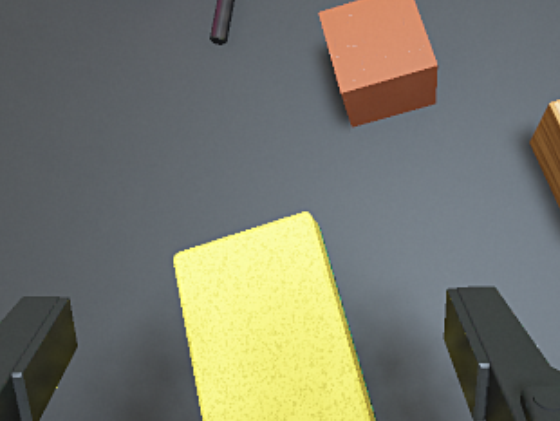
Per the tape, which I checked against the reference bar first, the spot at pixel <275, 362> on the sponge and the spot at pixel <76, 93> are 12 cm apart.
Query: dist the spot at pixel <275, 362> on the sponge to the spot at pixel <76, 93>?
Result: 12 cm
